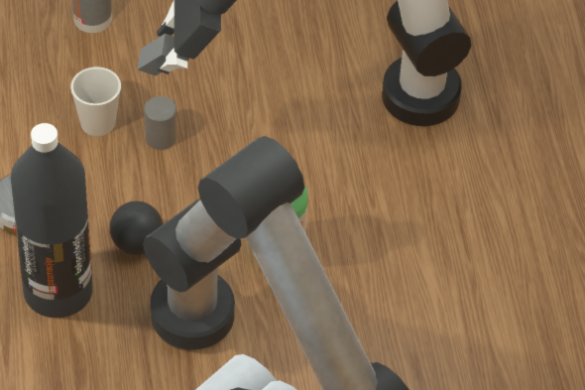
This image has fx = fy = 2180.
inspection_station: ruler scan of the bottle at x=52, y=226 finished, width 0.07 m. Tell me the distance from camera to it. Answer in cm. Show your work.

Physical span ≈ 7.0 cm (from the question)
Endpoints: (14, 223), (88, 217)
Span in pixels = √((88 - 14)² + (223 - 217)²) = 74 px
Distance from the camera = focal length × physical span / span in pixels = 2180 × 7.0 / 74 = 206.2 cm
